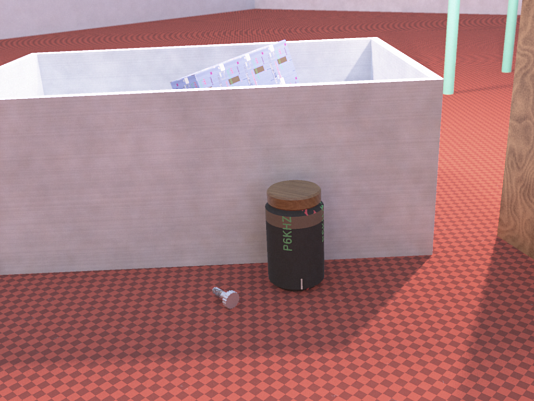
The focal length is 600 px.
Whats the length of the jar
4.9 in
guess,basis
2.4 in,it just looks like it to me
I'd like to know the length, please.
4.9 in
